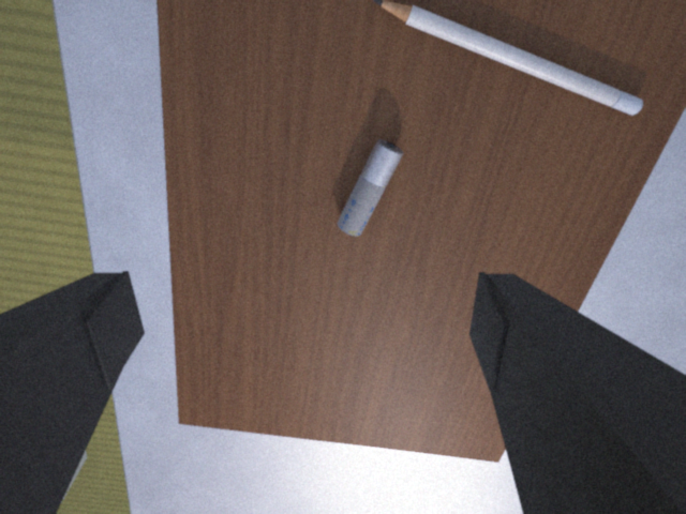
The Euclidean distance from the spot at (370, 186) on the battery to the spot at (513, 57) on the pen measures 0.086 m.
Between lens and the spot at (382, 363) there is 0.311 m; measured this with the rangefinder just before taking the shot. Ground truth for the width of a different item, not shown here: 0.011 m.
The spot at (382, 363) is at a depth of 0.311 m.
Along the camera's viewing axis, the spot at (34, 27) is 0.891 m out.
